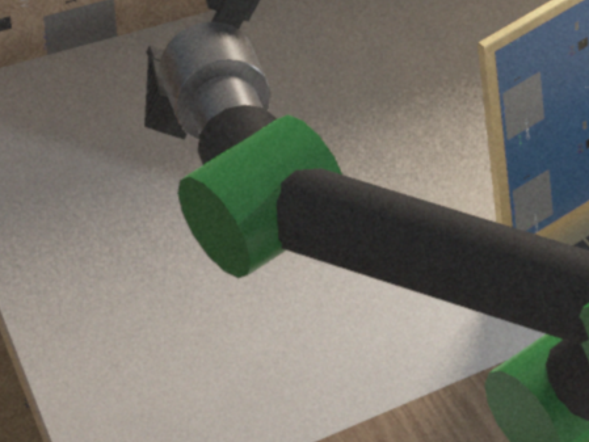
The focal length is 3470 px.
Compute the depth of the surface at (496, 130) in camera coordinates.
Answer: About 2.59 m.
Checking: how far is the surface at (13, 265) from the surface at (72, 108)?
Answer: About 0.17 m.
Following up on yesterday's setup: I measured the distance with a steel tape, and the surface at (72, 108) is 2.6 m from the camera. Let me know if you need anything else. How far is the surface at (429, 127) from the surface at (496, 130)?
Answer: About 0.18 m.
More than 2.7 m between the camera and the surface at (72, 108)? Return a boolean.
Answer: False
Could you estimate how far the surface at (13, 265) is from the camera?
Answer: About 2.5 m.
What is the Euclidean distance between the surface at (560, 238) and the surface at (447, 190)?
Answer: About 0.1 m.
